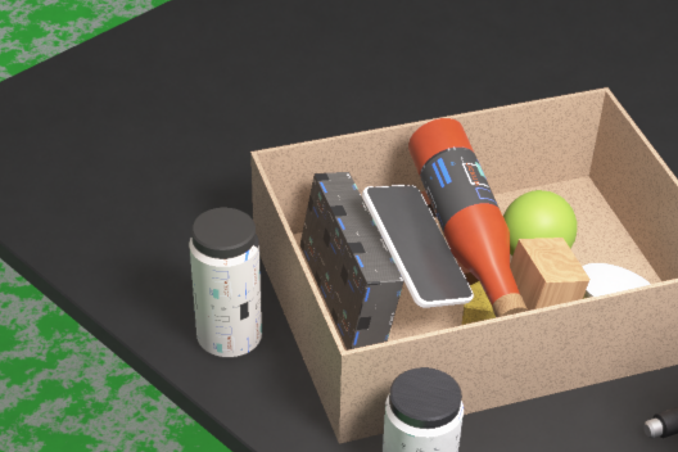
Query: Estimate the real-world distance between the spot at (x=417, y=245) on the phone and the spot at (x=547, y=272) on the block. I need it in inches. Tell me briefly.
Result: I'd say 5 inches.
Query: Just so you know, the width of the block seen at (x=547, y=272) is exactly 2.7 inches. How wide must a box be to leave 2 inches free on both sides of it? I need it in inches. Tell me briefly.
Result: That would be 6.7 inches.
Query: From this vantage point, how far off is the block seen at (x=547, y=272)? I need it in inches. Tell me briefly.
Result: It's 56.2 inches away.
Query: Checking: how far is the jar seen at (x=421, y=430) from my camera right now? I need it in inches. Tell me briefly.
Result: 51.1 inches from the camera.
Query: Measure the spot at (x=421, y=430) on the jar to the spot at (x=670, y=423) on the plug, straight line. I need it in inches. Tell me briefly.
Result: I get 11.3 inches.
